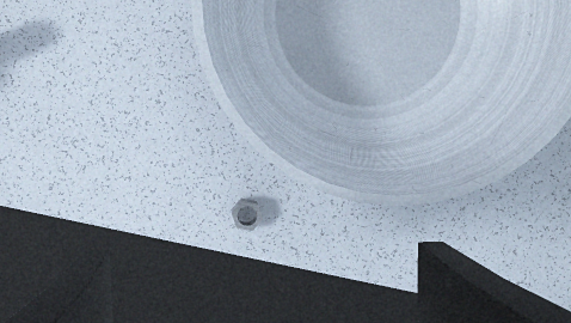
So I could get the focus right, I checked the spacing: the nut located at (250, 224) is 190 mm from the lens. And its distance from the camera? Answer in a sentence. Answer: In camera coordinates, the nut located at (250, 224) has a depth of 190 mm.
